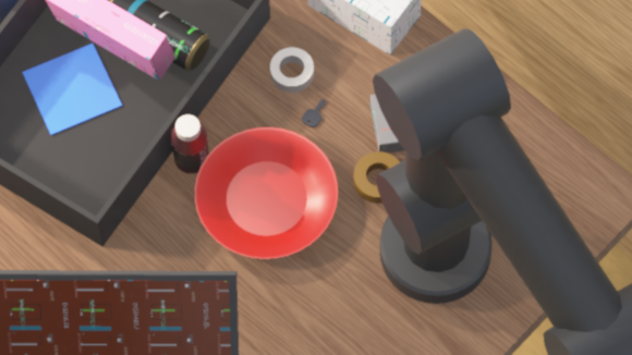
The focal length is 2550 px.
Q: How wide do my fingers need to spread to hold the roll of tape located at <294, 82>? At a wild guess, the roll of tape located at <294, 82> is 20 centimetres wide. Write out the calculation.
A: Distance ≈ 325.2 cm
Opposite edges: (270, 70), (313, 70)
Size in pixels = 313 - 270 = 43 px
Actual size = distance * size in pixels / focal length = 325.2 * 43 / 2550 = 5.5 cm
